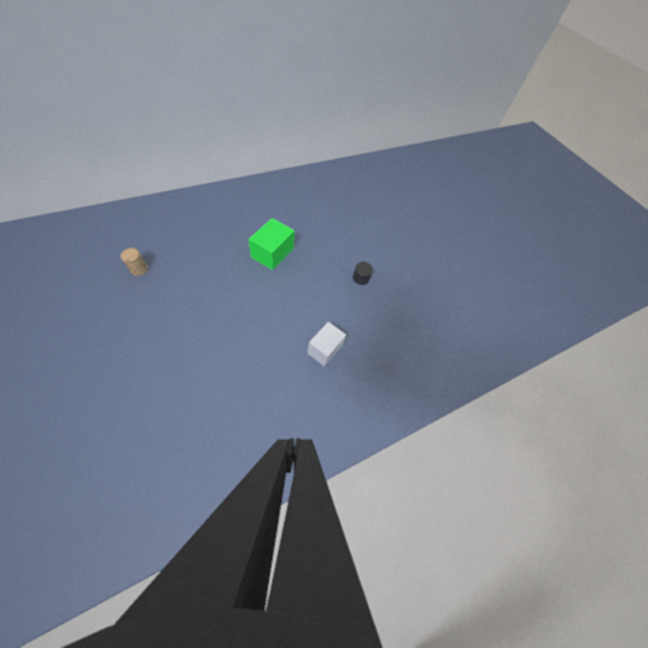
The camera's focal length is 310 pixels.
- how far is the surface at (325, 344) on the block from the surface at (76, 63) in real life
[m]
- 0.562 metres
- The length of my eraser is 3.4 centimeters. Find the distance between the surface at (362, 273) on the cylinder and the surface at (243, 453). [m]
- 0.314 metres
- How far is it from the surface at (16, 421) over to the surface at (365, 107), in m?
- 0.858 metres
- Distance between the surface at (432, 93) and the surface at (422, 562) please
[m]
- 1.271 metres
